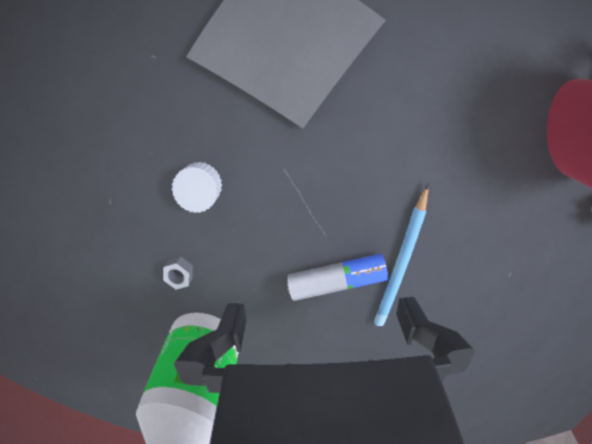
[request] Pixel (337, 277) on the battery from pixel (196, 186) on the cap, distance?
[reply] Approximately 104 mm.
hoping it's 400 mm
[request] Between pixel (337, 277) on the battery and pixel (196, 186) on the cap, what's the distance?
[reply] Approximately 104 mm.
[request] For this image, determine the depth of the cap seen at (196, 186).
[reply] Approximately 180 mm.
